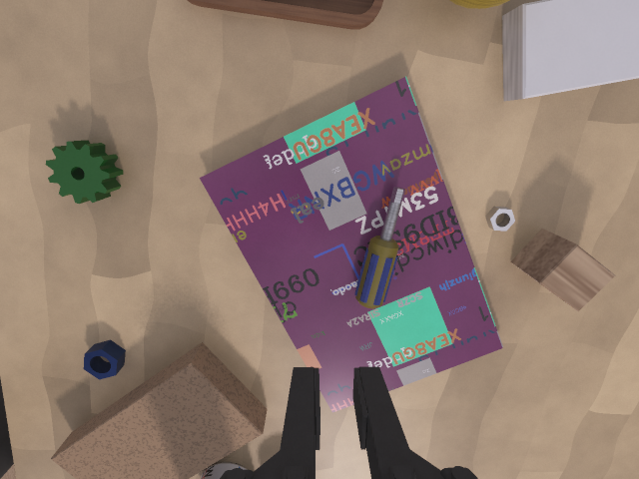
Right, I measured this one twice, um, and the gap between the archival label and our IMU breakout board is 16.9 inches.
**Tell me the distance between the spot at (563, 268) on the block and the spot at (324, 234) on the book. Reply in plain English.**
About 6.3 inches.

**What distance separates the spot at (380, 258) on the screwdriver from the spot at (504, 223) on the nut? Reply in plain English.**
I'd say 3.9 inches.

